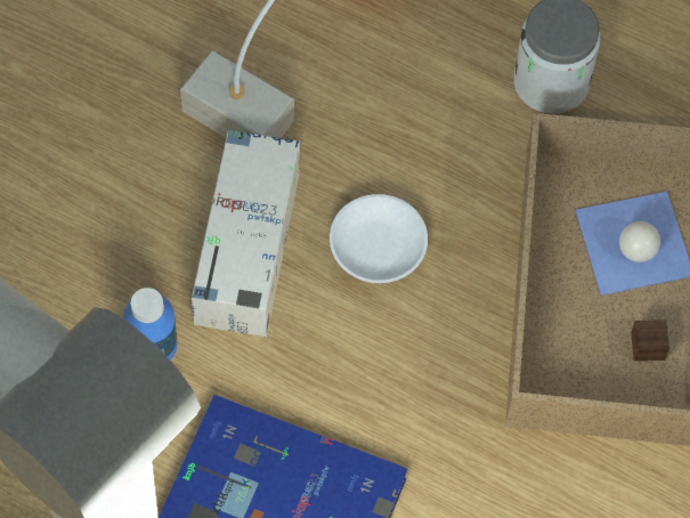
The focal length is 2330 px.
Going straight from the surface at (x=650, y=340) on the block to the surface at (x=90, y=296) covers 54 cm.
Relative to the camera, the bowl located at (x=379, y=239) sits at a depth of 230 cm.
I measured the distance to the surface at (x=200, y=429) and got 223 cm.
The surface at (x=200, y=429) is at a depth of 223 cm.
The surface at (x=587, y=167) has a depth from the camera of 239 cm.
